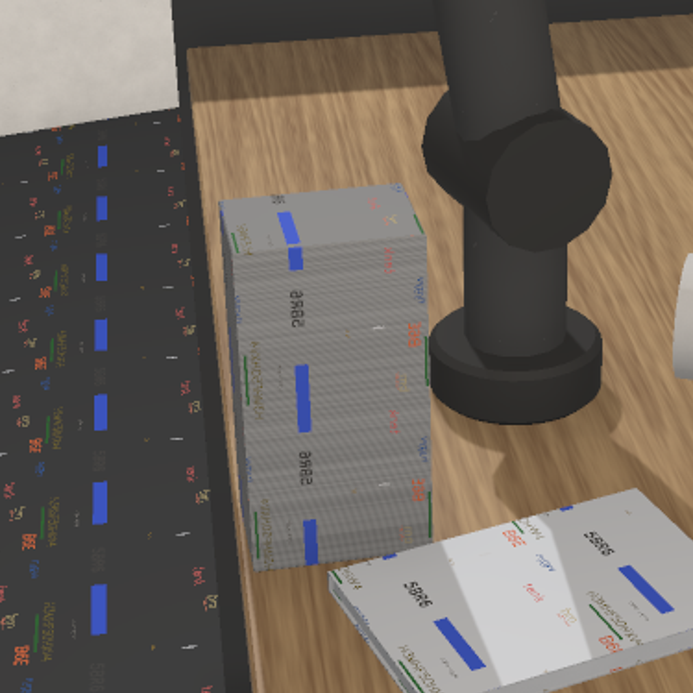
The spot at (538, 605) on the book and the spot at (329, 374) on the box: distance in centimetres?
15
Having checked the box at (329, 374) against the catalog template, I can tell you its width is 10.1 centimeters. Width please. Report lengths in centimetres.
10.1
